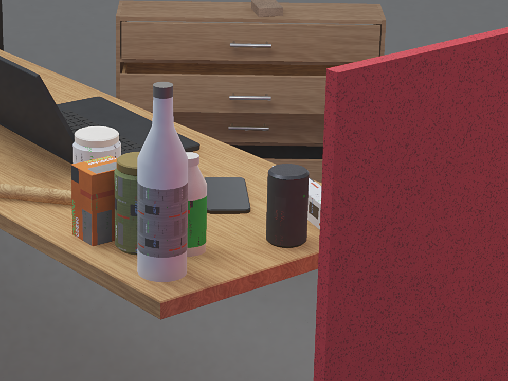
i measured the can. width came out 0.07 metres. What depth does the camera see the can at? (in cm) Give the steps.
Physical size ≈ 7.0 cm (your figure)
Opposite edges: (267, 205), (307, 206)
Size in pixels = sqrt((307 - 267)^2 + (206 - 205)^2) = 40 px
Focal length ≈ 1630 px
Depth = focal length * physical size / size in pixels = 1630 * 7.0 / 40 = 285.2 cm
